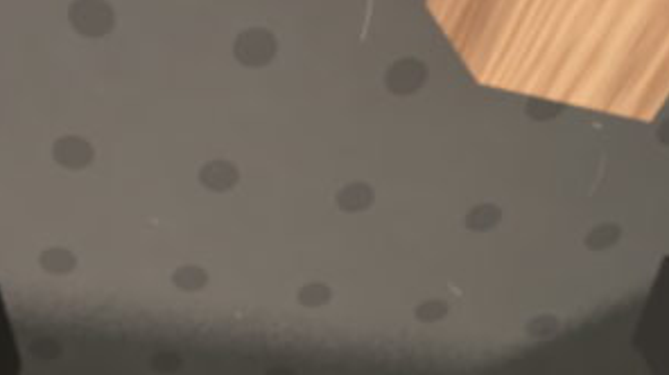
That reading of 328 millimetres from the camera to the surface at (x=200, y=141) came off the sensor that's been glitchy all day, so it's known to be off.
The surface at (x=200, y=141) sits 240 millimetres from the camera.
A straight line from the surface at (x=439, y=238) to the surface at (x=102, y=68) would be 141 millimetres long.
